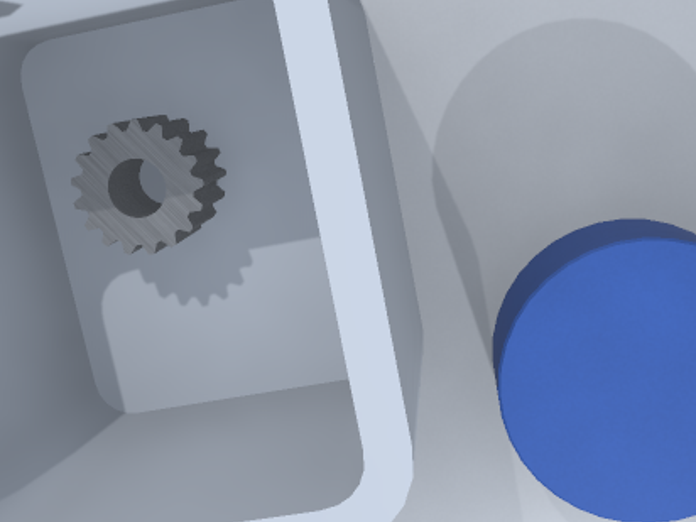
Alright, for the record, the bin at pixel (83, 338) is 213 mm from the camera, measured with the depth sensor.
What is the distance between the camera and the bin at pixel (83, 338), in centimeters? 21.3 centimetres.
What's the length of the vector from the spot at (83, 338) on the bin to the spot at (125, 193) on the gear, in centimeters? 3.5 centimetres.
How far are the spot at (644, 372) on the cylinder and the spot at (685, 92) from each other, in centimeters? 5.4 centimetres.
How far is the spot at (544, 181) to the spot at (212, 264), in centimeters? 6.7 centimetres.
